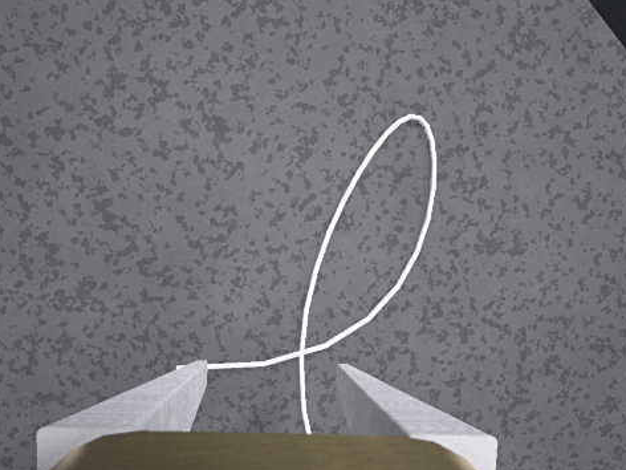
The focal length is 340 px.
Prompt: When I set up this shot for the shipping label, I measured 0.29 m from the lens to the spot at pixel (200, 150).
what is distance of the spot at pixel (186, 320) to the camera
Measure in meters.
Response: 0.28 m

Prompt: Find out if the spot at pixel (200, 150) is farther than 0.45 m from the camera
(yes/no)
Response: No

